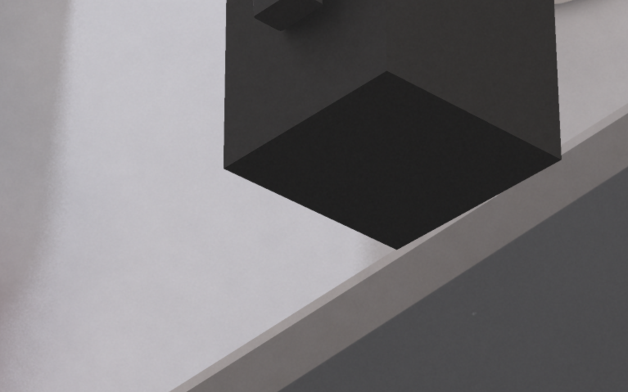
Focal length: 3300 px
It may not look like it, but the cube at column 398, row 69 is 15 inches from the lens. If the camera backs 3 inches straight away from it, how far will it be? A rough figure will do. 18 inches
